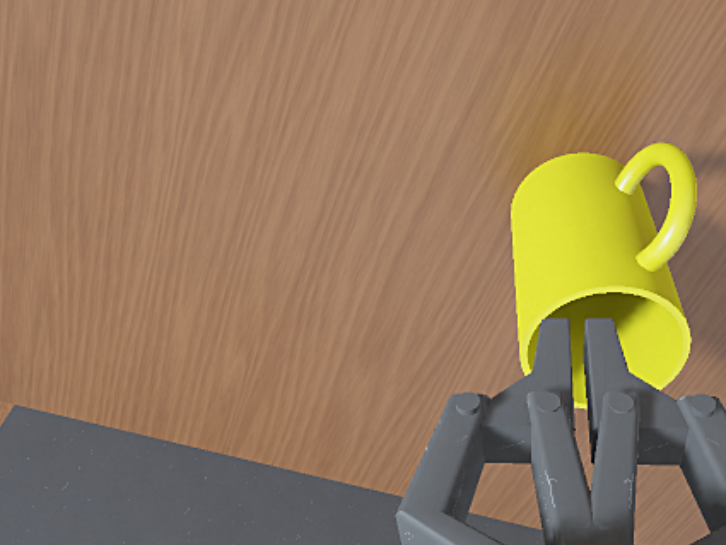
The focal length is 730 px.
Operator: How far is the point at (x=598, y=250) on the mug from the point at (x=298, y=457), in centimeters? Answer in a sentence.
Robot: Taking depth into account, the point at (x=598, y=250) on the mug and the point at (x=298, y=457) are 30.4 cm apart.
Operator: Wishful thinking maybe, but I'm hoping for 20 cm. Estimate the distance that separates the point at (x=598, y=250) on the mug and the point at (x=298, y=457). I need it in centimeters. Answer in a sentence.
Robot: From the point at (x=598, y=250) on the mug to the point at (x=298, y=457) it is 30.4 cm.
